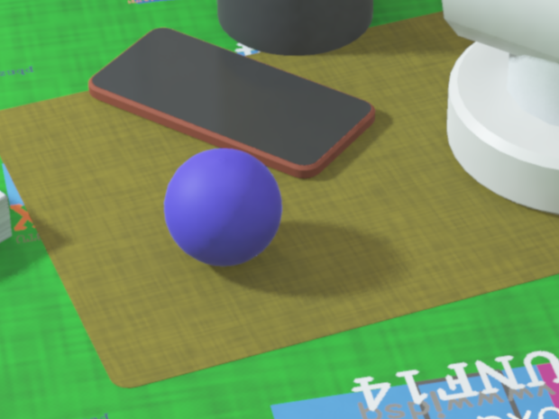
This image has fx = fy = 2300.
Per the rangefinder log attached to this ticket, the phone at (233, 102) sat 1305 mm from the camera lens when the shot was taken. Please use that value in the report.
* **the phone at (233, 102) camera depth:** 1305 mm
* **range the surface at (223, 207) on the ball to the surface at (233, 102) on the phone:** 154 mm
